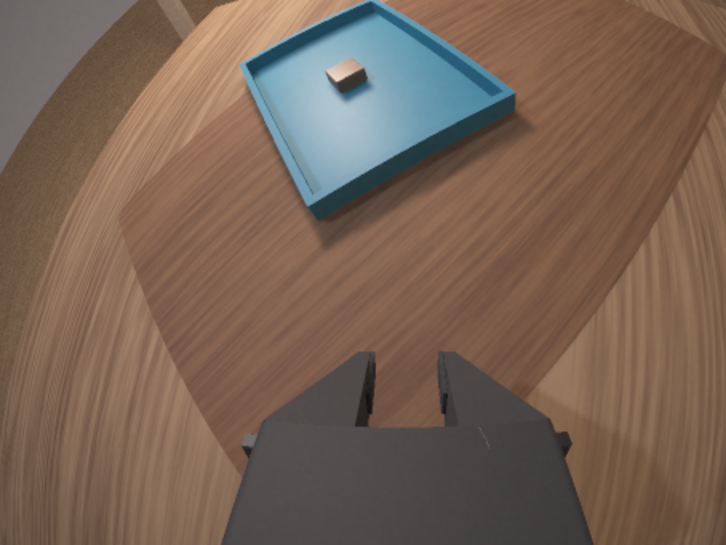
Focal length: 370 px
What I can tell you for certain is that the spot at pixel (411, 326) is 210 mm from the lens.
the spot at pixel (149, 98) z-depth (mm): 434
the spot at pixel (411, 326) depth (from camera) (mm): 210
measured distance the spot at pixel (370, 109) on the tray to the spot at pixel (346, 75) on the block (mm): 43
